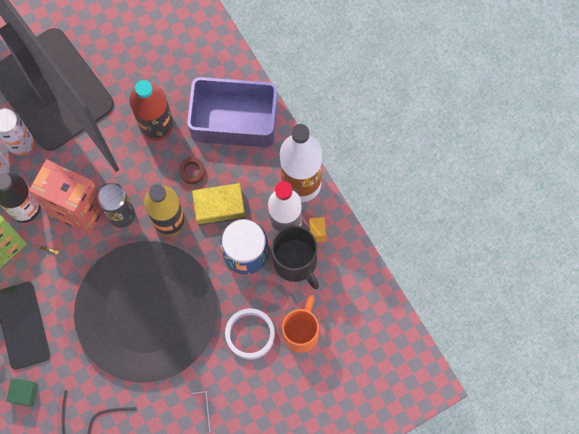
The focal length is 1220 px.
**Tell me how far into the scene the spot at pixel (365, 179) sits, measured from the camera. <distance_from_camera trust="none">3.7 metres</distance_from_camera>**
Approximately 3.1 metres.

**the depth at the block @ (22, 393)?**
Approximately 2.23 metres.

